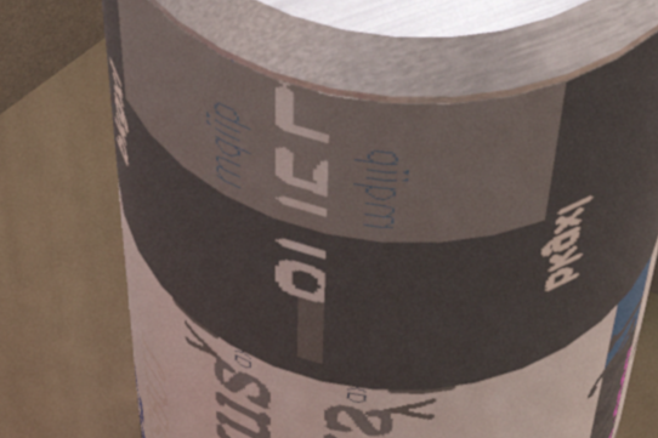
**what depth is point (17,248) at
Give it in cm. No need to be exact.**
about 35 centimetres

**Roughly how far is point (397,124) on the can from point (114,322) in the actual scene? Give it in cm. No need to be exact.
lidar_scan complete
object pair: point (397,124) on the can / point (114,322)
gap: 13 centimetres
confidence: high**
13 centimetres

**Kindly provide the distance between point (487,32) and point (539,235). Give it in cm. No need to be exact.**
about 3 centimetres

